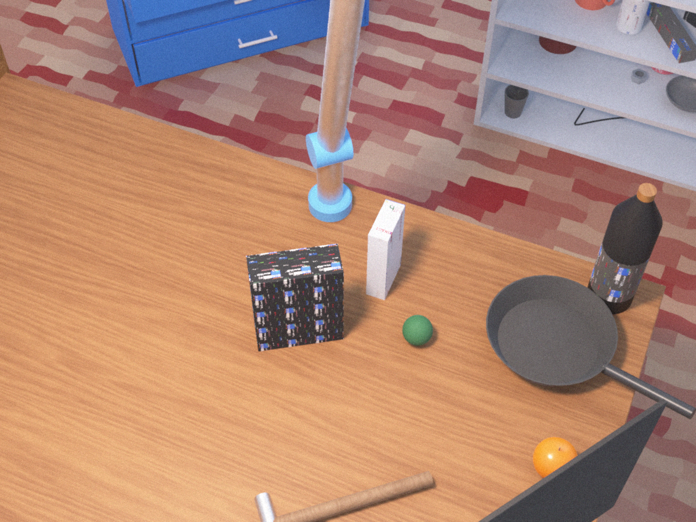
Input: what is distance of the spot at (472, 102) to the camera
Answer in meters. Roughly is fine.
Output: Approximately 3.2 meters.
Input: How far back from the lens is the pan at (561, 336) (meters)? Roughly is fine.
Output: Roughly 1.9 meters.
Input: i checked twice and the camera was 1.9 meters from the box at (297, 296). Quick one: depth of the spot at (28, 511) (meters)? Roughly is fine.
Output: 1.8 meters.
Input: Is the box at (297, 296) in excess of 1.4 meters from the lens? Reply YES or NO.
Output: YES
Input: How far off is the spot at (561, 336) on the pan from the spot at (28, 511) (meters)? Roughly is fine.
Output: Straight line: 1.1 meters.
